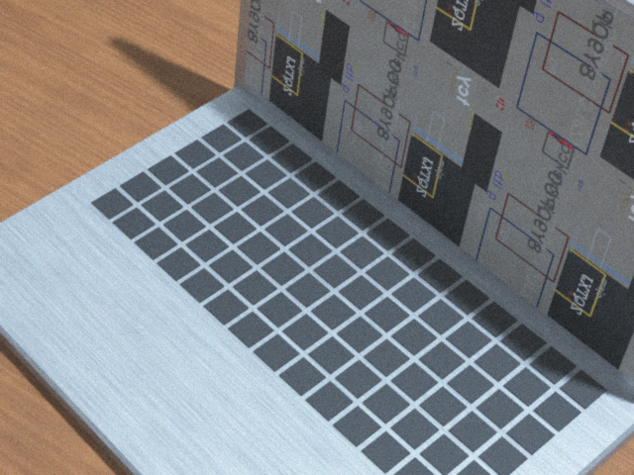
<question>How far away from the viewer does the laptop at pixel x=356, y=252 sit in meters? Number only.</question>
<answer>0.68</answer>
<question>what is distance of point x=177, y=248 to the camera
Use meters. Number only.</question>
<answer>0.681</answer>
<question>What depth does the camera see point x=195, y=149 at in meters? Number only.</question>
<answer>0.728</answer>
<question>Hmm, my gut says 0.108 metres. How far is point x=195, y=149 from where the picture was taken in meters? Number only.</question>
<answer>0.728</answer>
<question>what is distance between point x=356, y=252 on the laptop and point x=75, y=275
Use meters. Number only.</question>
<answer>0.144</answer>
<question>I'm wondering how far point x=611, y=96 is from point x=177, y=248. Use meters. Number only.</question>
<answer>0.243</answer>
